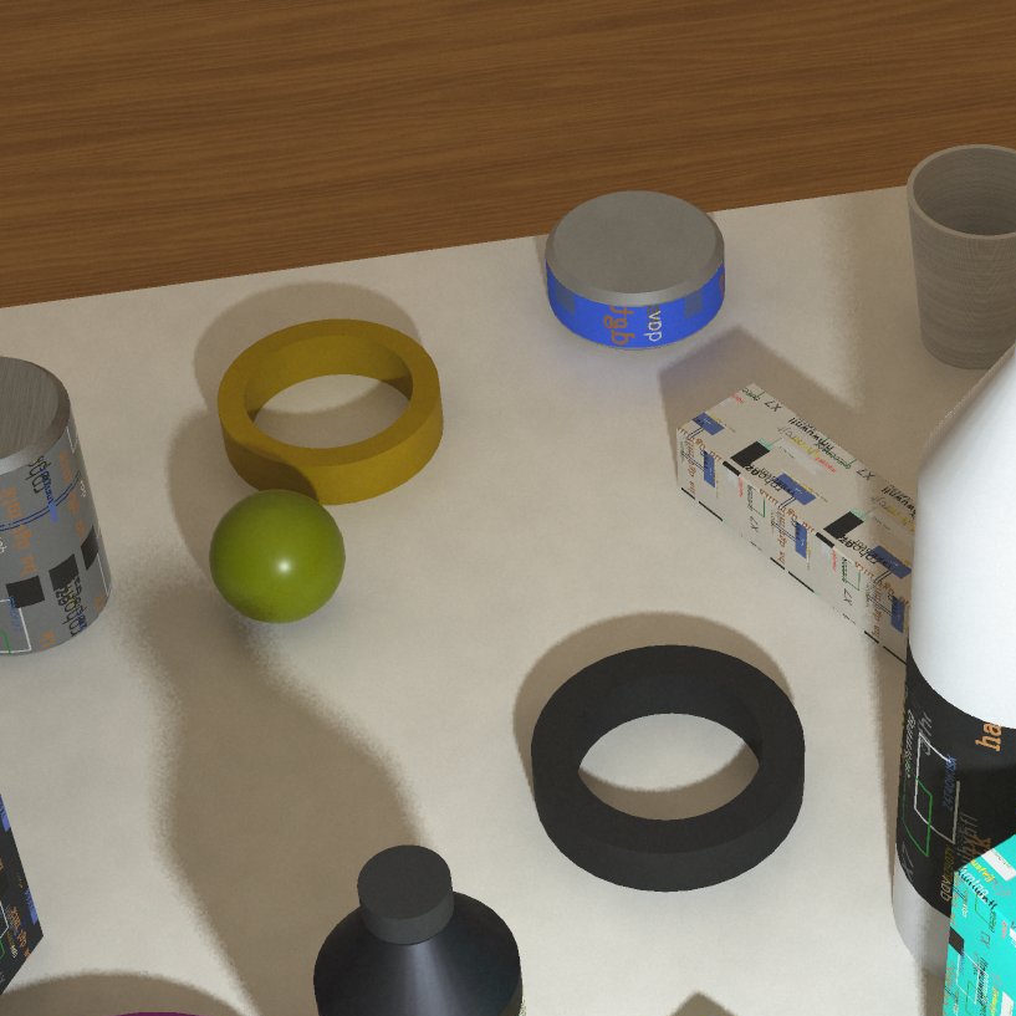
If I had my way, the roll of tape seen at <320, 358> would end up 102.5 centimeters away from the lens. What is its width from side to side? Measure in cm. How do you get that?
Depth ≈ 123.3 cm
Opposite edges: (221, 426), (441, 398)
Apparent span = √((441 - 221)² + (426 - 398)²) = 222 px
Focal length ≈ 2750 px
Real span = depth × apparent span / focal length = 123.3 × 222 / 2750 = 10.0 cm
